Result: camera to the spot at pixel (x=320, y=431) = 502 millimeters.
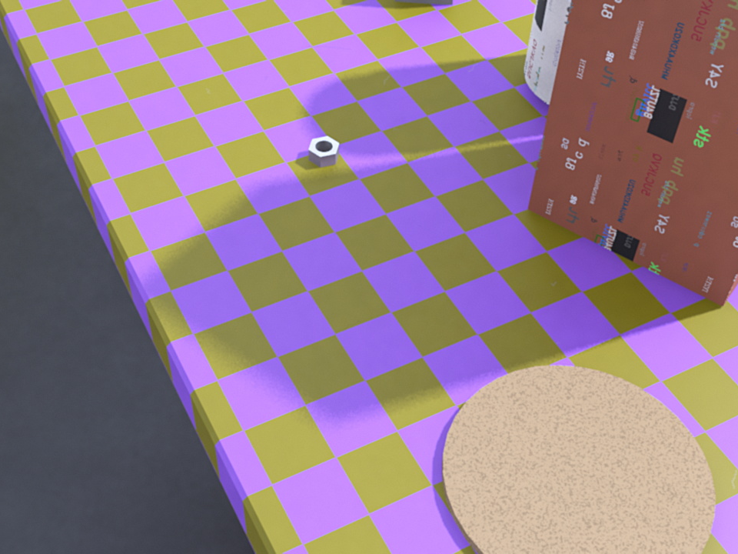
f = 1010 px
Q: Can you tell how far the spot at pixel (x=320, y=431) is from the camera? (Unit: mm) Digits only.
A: 502
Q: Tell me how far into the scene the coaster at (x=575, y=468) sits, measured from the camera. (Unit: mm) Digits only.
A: 487
